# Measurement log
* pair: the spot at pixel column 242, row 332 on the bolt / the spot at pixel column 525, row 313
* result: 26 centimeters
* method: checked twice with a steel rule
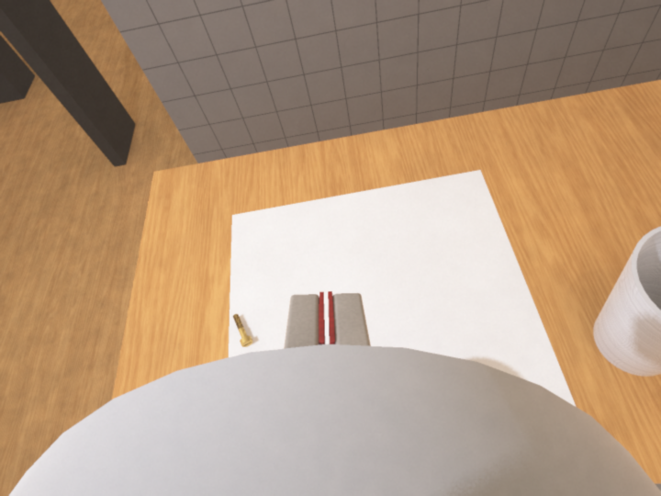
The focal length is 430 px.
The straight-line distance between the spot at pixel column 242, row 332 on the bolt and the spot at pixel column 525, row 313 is 26 centimeters.
